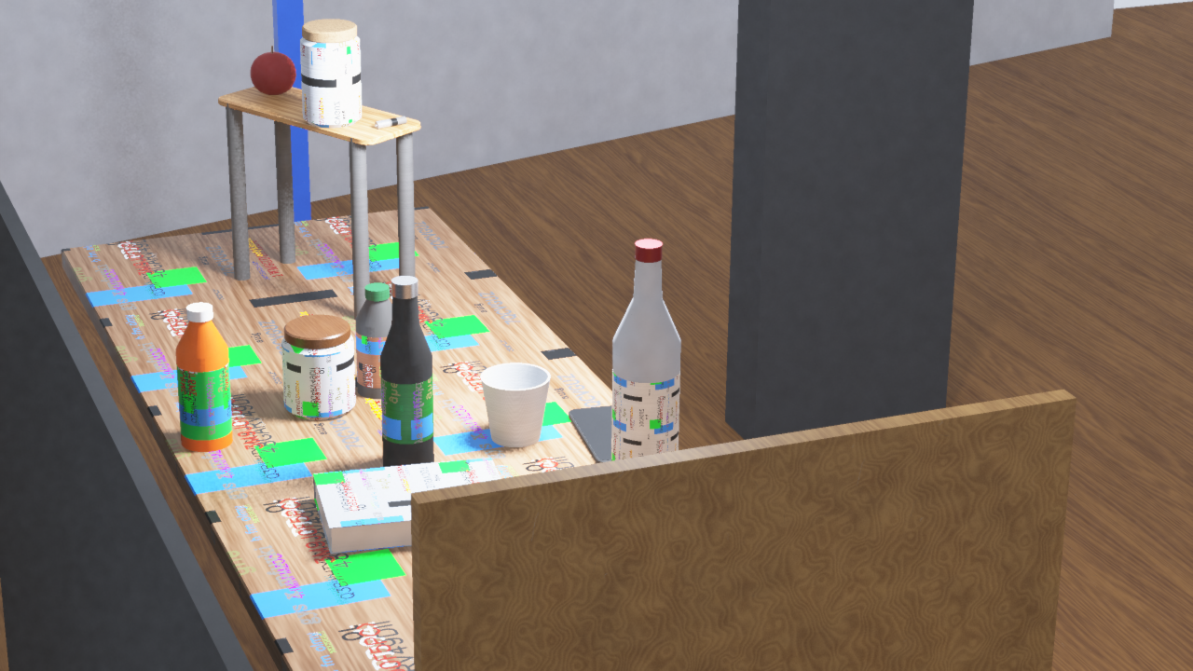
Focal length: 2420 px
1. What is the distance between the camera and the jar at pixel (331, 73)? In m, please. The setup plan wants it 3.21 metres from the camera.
Depth: 3.16 metres.
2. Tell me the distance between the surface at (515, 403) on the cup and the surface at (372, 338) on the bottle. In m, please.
It comes to 0.24 metres.
